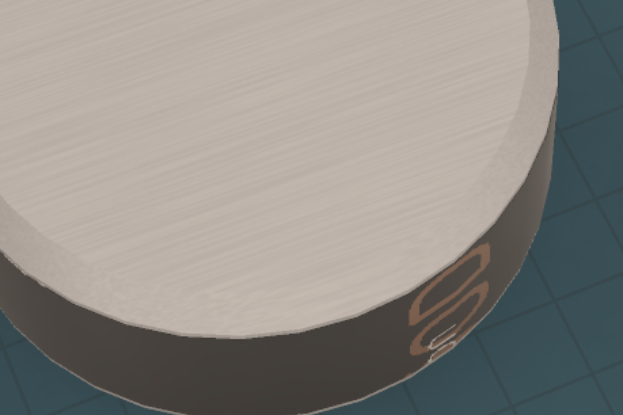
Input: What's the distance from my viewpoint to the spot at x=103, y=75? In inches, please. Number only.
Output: 14.1
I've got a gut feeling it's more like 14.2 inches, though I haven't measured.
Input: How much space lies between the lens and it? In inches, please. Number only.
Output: 14.1
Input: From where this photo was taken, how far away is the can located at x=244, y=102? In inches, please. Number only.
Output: 14
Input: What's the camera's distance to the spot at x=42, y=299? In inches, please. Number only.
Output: 14
